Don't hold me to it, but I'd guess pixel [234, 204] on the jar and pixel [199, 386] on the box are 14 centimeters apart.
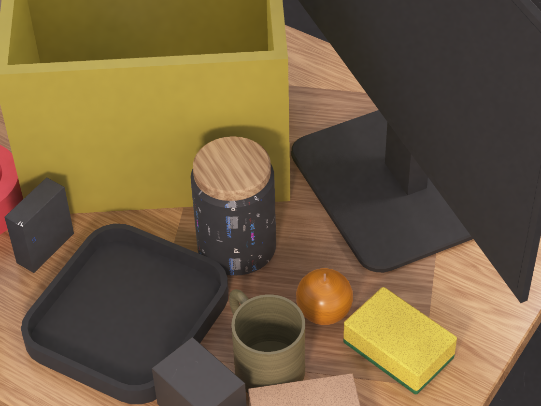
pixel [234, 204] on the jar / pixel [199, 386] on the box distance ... 20 centimeters
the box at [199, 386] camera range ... 129 centimeters
